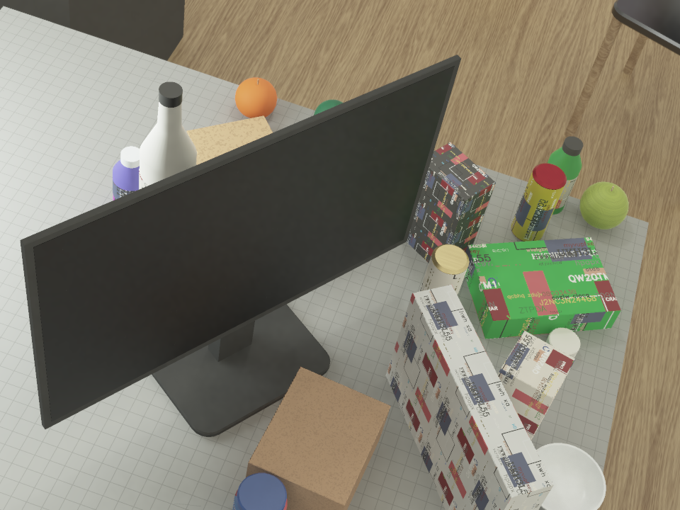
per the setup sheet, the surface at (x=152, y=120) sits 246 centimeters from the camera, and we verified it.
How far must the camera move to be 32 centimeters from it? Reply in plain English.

That comes to 214 centimeters.

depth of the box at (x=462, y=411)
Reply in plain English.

It's 182 centimeters away.

